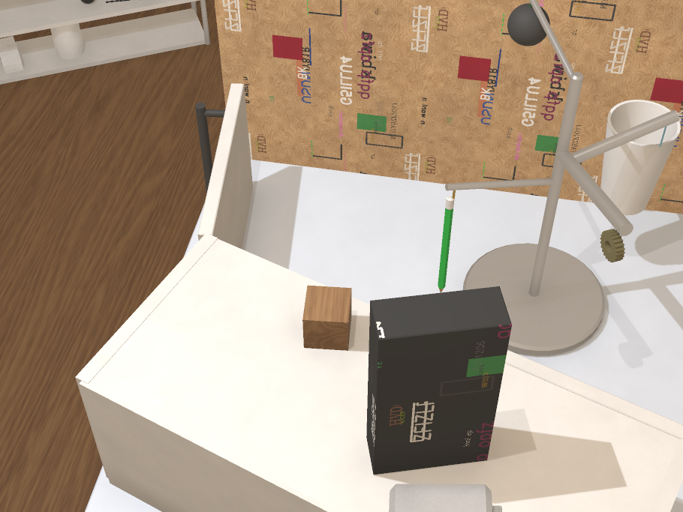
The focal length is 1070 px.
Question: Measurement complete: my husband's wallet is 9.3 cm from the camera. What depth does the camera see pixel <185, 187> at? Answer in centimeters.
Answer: 249.4 cm

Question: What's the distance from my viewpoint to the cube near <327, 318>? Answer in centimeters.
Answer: 88.7 cm

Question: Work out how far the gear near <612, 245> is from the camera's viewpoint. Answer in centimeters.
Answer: 91.5 cm

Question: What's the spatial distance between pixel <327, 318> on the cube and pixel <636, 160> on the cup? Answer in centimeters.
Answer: 37 cm

